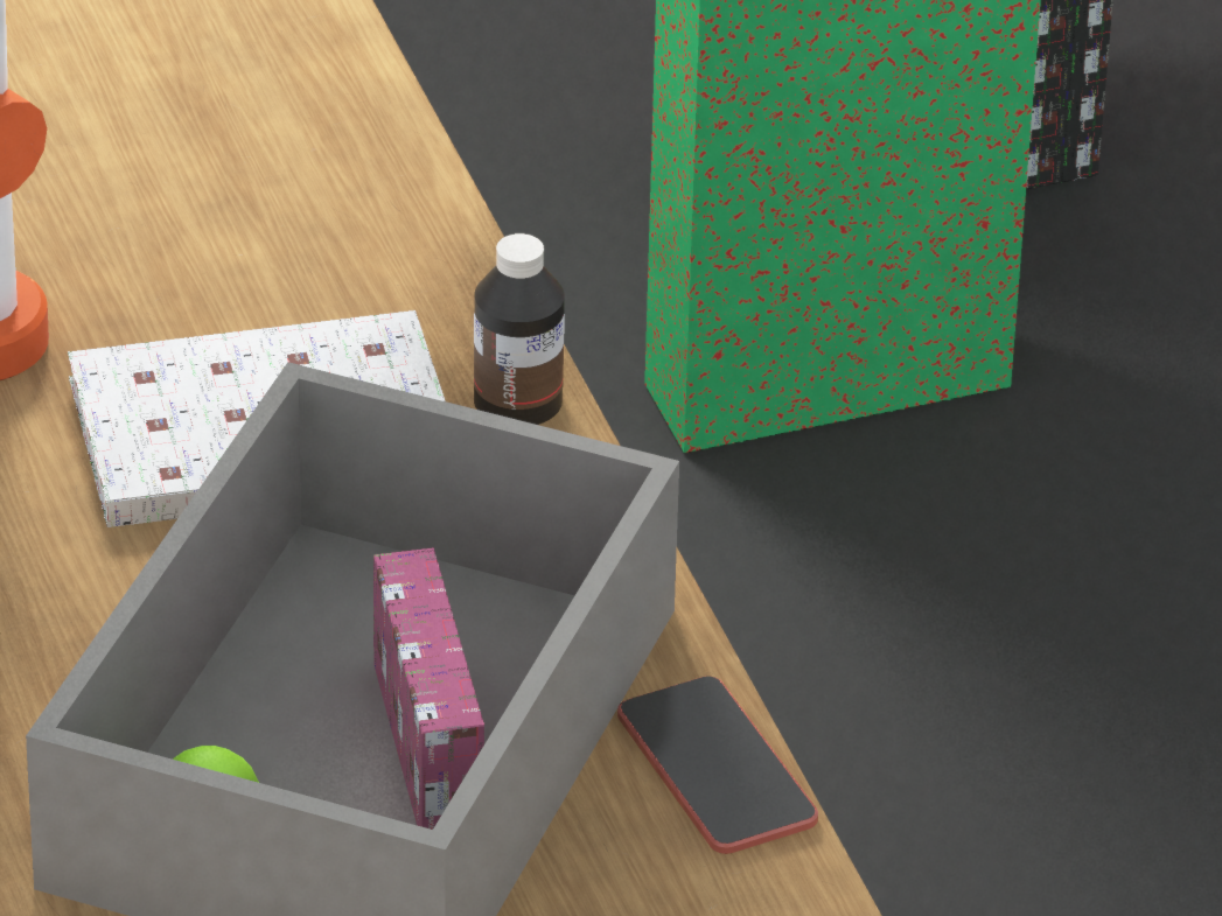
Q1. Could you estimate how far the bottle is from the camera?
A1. 388 centimetres or so.

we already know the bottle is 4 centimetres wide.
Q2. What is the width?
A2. 4 centimetres

